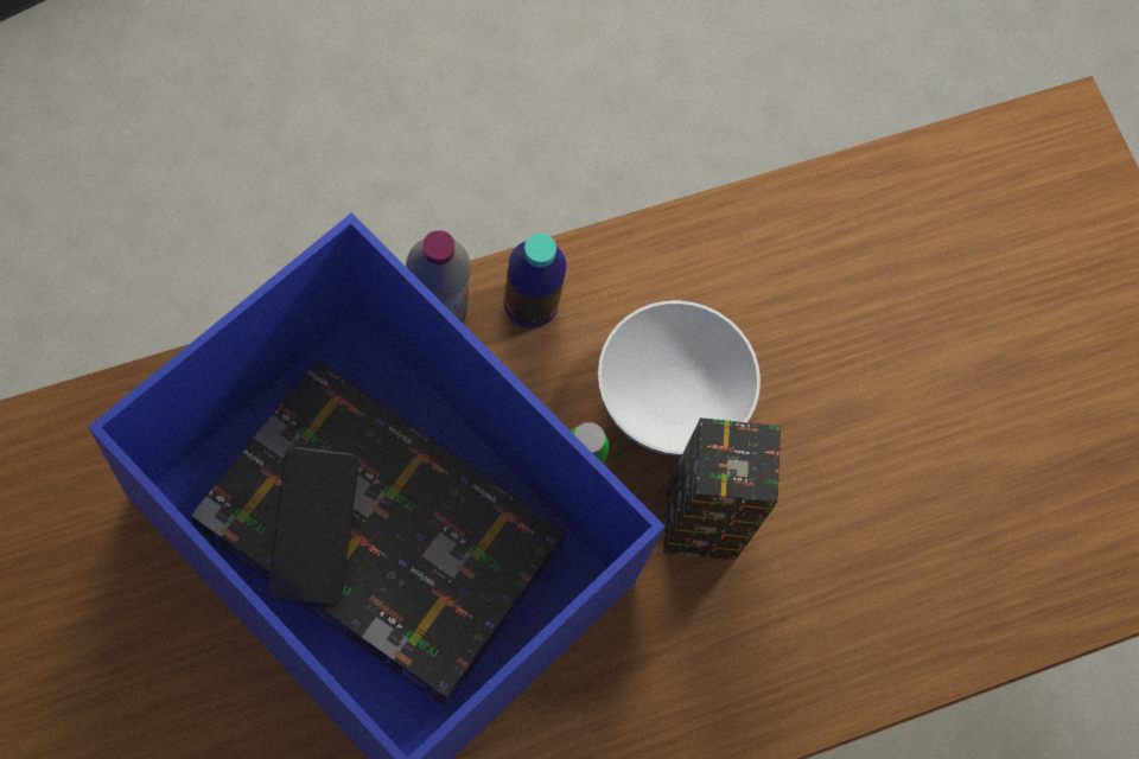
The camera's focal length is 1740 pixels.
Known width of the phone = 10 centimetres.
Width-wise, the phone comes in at 10 centimetres.
